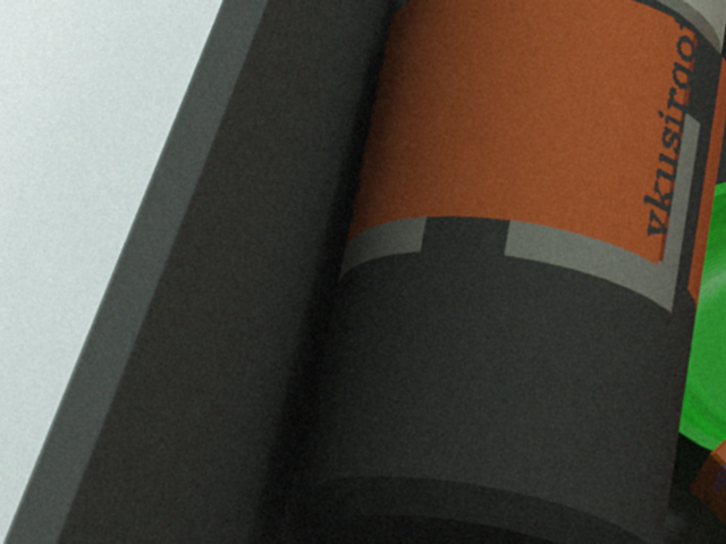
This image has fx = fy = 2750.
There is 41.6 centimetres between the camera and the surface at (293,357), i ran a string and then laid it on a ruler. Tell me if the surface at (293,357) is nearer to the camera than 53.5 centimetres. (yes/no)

yes

